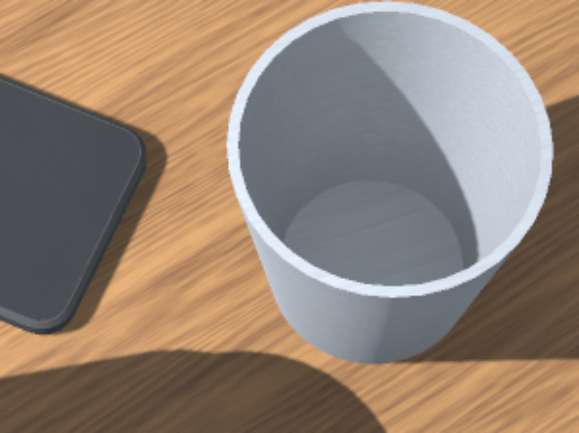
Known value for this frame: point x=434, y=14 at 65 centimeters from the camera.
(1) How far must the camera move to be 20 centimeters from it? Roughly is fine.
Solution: Going by the figure you gave, it's 45 centimeters.
